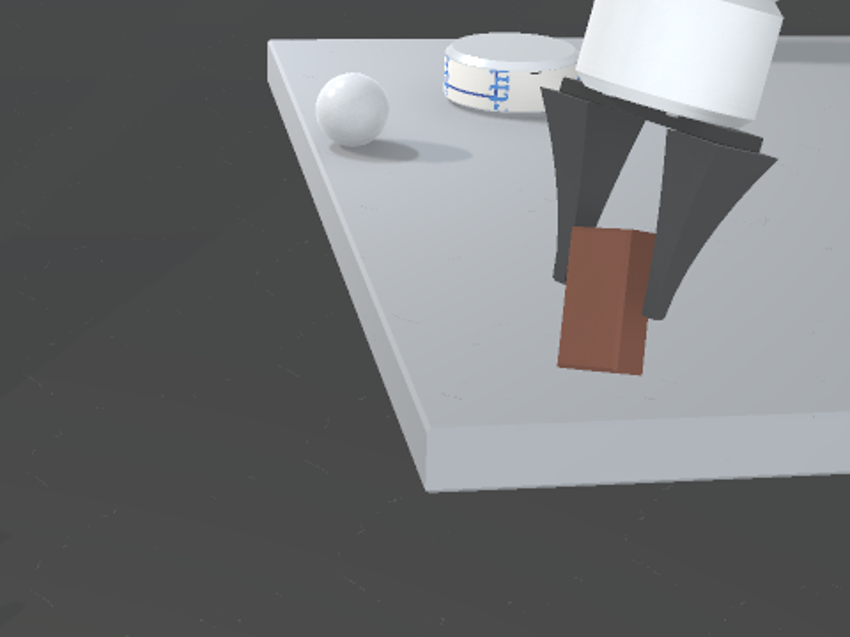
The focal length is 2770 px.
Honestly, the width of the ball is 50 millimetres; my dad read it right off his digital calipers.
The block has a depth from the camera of 1230 millimetres.
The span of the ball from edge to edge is 50 millimetres.
